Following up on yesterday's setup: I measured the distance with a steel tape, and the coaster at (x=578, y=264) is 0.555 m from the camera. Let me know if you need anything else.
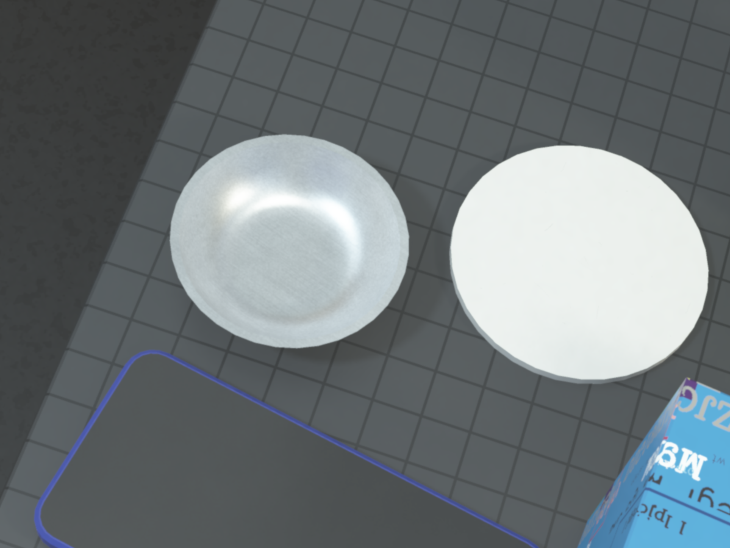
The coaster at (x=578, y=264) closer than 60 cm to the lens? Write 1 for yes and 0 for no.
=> 1
